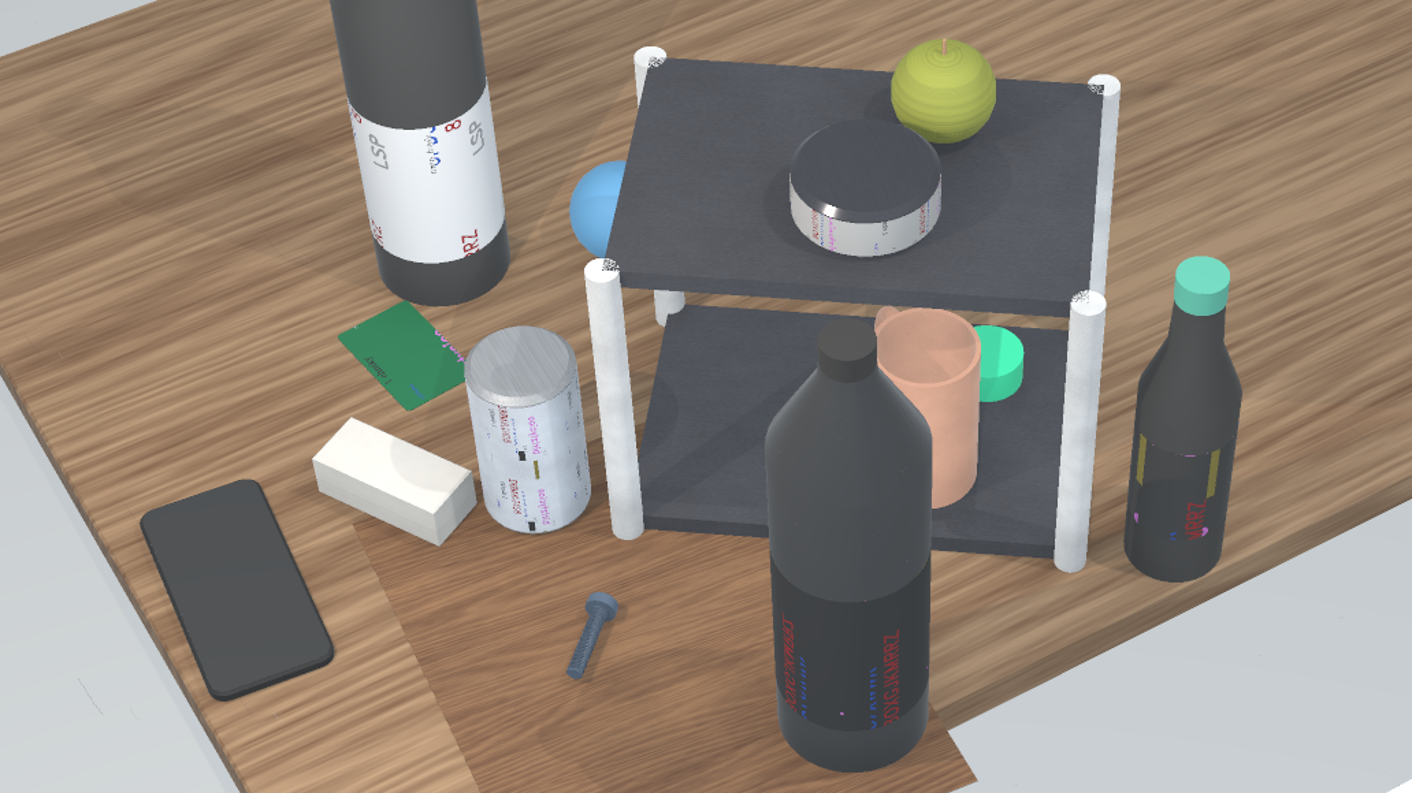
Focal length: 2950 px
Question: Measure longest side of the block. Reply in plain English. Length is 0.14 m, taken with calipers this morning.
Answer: The stated value is 0.14 m.

